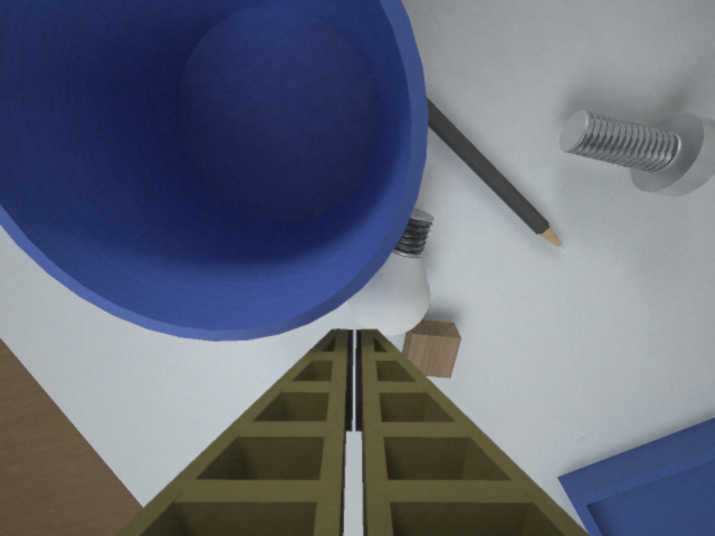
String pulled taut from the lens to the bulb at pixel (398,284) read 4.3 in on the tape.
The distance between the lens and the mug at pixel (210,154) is 4.5 in.
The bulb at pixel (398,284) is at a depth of 4.3 in.
